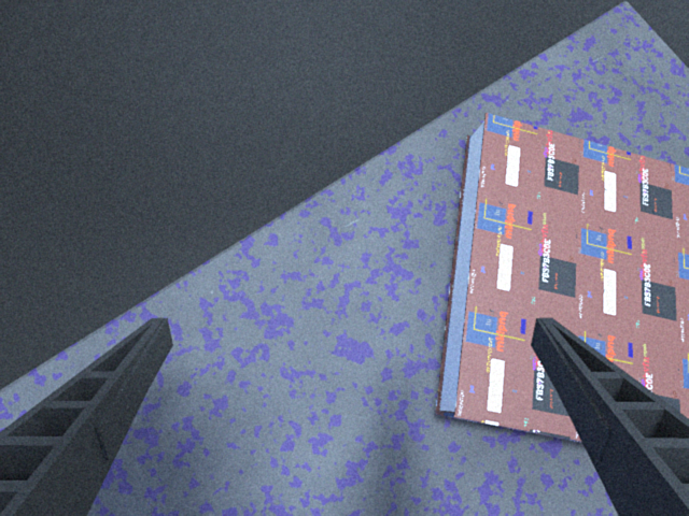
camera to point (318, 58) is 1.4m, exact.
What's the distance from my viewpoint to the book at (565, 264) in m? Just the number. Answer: 0.276
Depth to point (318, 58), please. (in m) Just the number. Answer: 1.4
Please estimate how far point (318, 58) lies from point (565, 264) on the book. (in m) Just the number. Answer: 1.293
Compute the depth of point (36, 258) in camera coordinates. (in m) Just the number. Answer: 1.106
